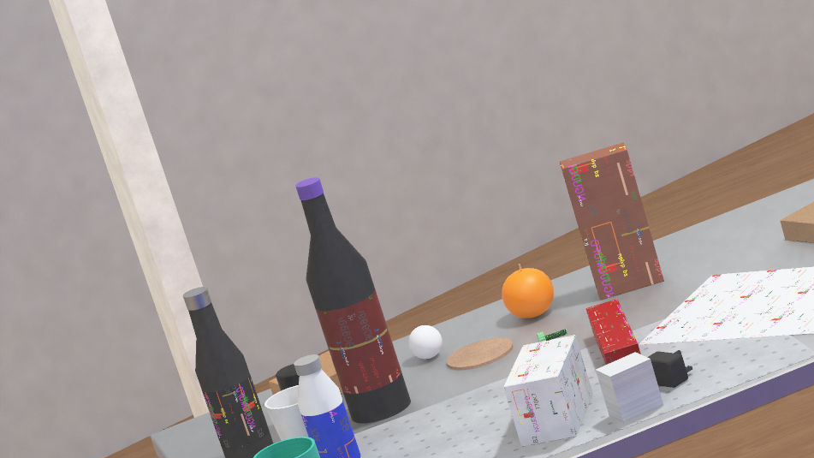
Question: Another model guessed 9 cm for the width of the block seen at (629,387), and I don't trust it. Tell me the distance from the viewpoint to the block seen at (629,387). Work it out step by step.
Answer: Physical size ≈ 6.1 cm
Opposite edges: (604, 395), (655, 380)
Size in the image = √((655 − 604)² + (395 − 380)²) = 53 px
Focal length ≈ 2740 px
Distance from the camera = focal length × physical size / size in the image = 2740 × 6.1 / 53 = 315.4 cm
